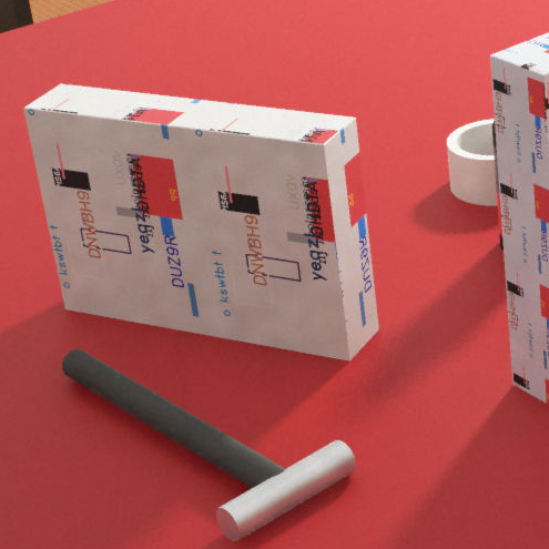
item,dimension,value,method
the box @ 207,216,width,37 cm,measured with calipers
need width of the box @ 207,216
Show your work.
True span = 37.0 cm, as given
No estimate is needed, so the answer is 37.0 cm.
